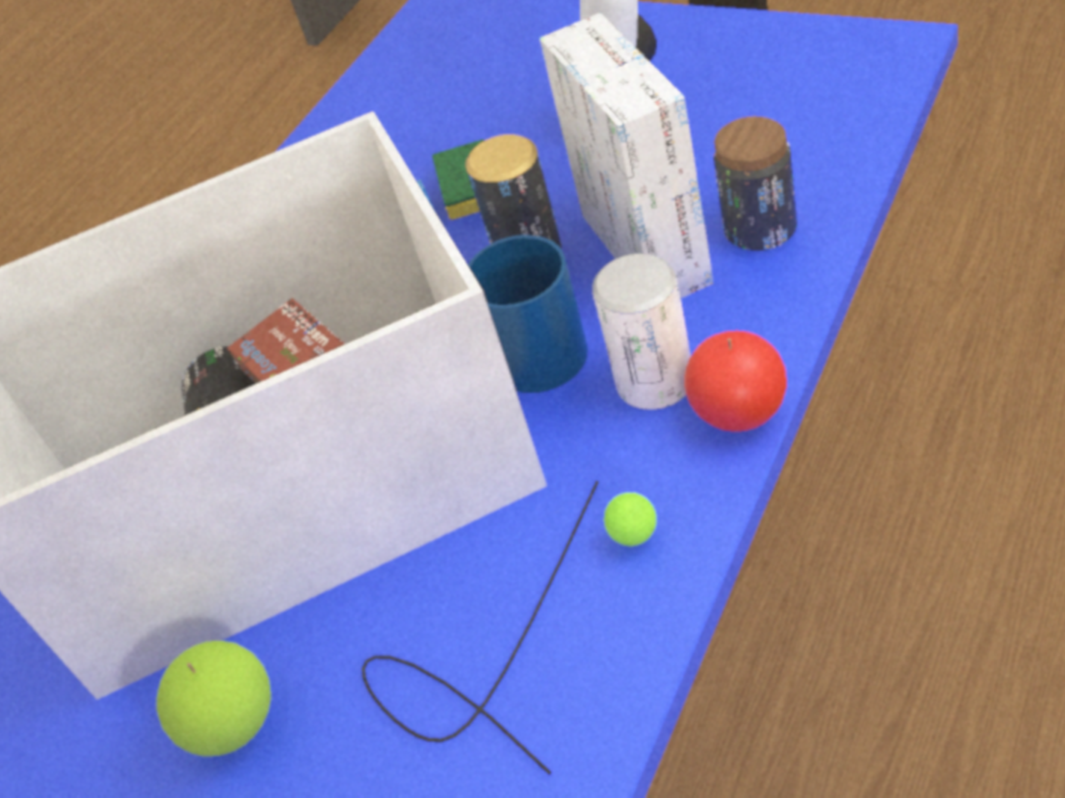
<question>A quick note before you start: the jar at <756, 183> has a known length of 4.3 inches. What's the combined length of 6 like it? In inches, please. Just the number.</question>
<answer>25.8</answer>
